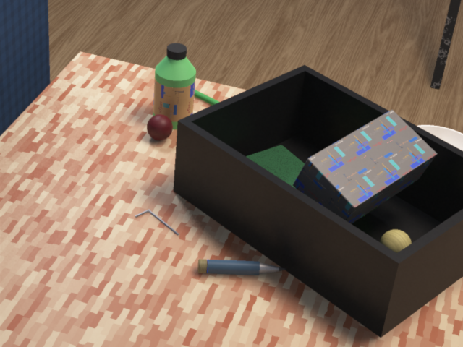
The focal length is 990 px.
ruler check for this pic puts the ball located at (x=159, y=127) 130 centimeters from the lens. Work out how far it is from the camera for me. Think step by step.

Depth ≈ 130.0 cm (as stated)
So the depth is 130.0 cm.
